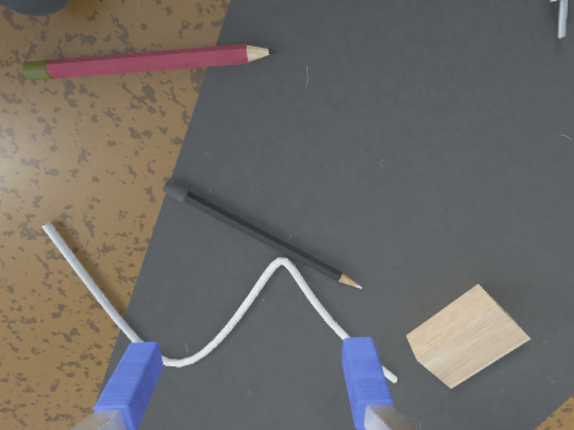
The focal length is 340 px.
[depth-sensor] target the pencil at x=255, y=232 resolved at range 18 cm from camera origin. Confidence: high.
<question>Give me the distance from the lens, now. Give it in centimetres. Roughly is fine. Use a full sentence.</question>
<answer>Measured from the camera, the pencil at x=255, y=232 is 18 cm away.</answer>
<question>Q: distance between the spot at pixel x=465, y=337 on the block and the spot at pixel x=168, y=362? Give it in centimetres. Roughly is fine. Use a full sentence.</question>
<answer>The segment joining the spot at pixel x=465, y=337 on the block and the spot at pixel x=168, y=362 has a length of 18 cm.</answer>
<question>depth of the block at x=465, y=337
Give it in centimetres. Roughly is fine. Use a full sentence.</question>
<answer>The distance between the lens and the block at x=465, y=337 is 19 cm.</answer>
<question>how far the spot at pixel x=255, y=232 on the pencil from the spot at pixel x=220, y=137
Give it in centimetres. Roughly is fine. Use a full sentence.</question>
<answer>Going straight from the spot at pixel x=255, y=232 on the pencil to the spot at pixel x=220, y=137 covers 5 cm.</answer>
